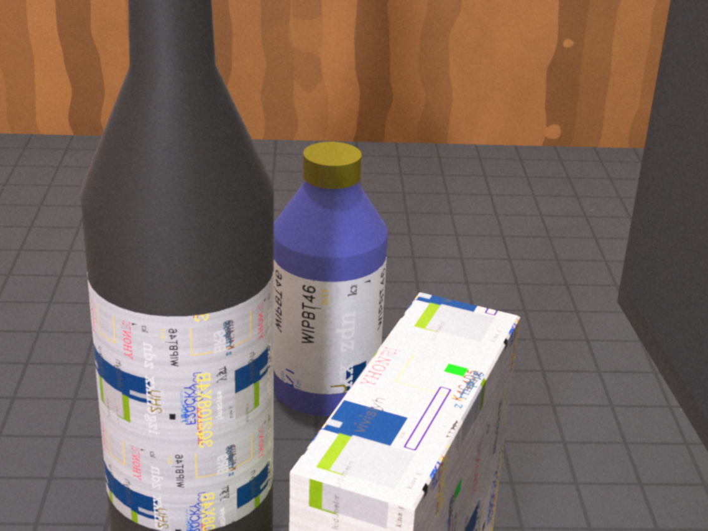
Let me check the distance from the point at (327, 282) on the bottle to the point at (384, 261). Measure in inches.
About 1.5 in

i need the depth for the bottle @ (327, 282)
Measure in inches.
About 23.3 in

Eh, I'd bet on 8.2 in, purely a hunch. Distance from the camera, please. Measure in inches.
About 23.3 in

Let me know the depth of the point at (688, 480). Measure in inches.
About 23.6 in

